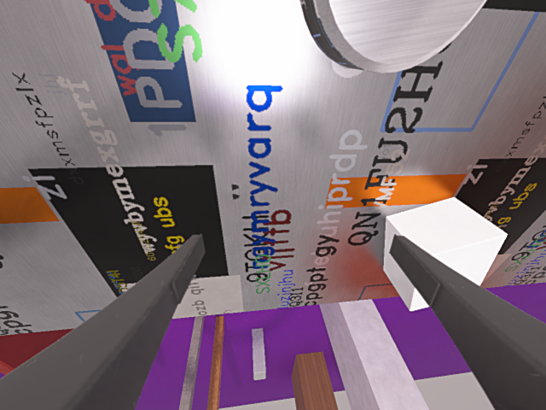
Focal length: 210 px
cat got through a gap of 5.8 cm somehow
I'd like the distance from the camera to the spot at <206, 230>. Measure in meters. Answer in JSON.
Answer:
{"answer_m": 0.196}
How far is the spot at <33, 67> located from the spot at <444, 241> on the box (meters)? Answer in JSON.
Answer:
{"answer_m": 0.295}
